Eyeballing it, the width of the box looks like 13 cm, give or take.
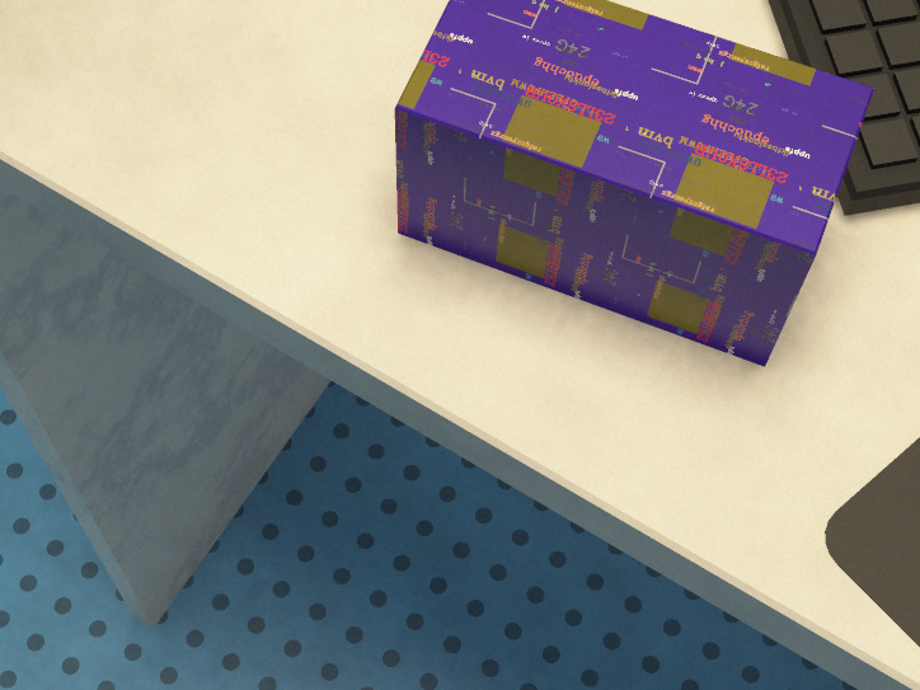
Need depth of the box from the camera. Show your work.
True size ≈ 13.1 cm
Edge pixels: (408, 82), (824, 229)
Size in the image = √((824 − 408)² + (229 − 82)²) = 441 px
Focal length ≈ 1620 px
Depth = focal length × true size / size in the image = 1620 × 13.1 / 441 = 48.1 cm
